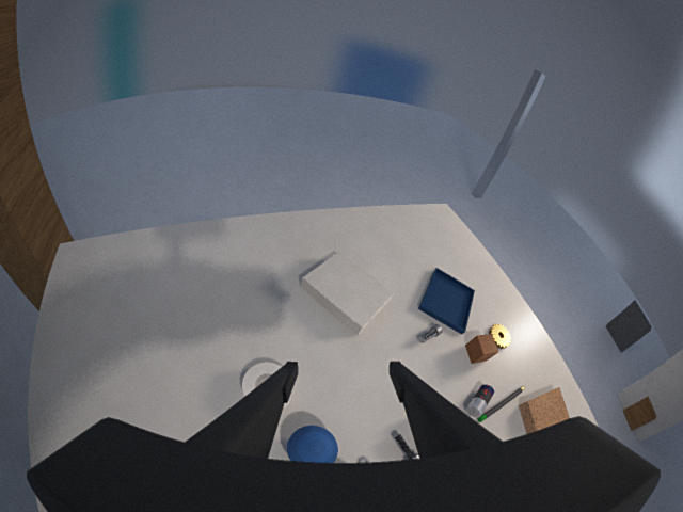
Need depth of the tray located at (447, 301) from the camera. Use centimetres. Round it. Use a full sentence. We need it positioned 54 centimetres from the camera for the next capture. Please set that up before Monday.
Relative to the camera, the tray located at (447, 301) sits at a depth of 48 centimetres.

